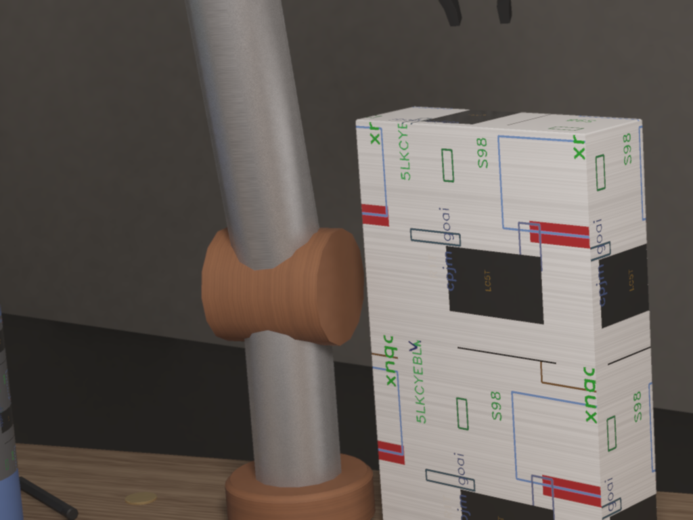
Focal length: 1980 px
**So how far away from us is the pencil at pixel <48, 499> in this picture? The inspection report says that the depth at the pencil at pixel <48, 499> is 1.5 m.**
1.5 m

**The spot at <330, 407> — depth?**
1.41 m

